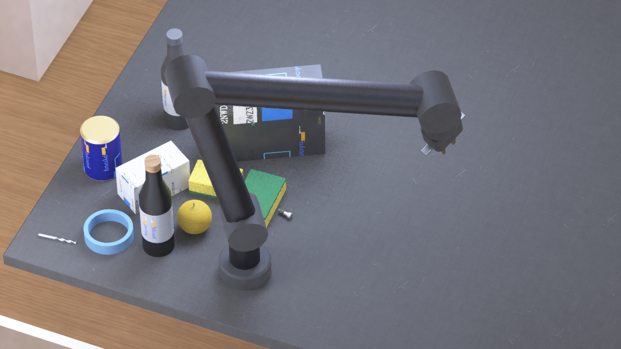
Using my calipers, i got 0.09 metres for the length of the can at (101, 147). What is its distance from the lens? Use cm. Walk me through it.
Real size ≈ 9.0 cm (your figure)
Endpoints: (98, 115), (103, 180)
Size in pixels = √((103 - 98)² + (180 - 115)²) = 65 px
Focal length ≈ 2830 px
Distance from the camera = focal length · real size / size in pixels = 2830 · 9.0 / 65 = 391.8 cm
